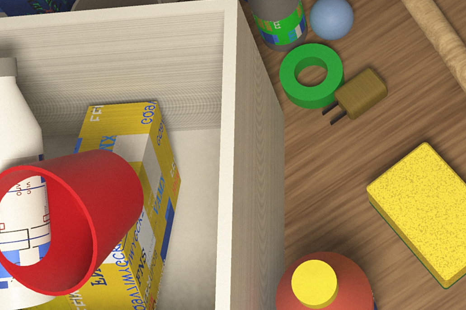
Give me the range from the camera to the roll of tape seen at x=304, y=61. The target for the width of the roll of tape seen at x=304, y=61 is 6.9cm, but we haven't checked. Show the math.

Physical span ≈ 5.9 cm
Edges: (281, 83), (343, 68)
Apparent span = √((343 - 281)² + (83 - 68)²) = 64 px
Focal length ≈ 870 px
Distance = focal length × physical span / apparent span = 870 × 5.9 / 64 = 80.2 cm
